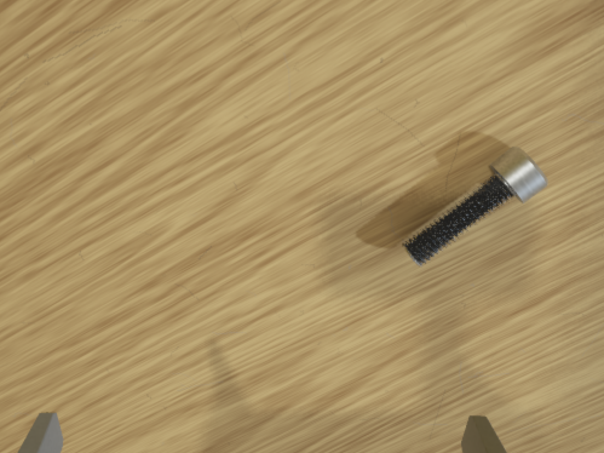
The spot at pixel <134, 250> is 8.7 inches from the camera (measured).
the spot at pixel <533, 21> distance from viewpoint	8 inches
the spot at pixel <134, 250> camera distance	8.7 inches
